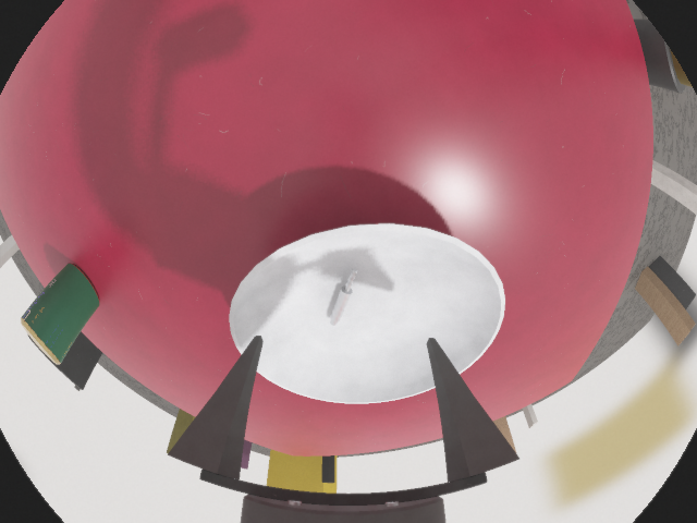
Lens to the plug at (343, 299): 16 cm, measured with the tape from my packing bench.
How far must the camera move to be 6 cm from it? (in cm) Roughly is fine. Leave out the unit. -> 10
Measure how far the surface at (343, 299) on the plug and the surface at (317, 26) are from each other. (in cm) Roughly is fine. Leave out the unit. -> 16
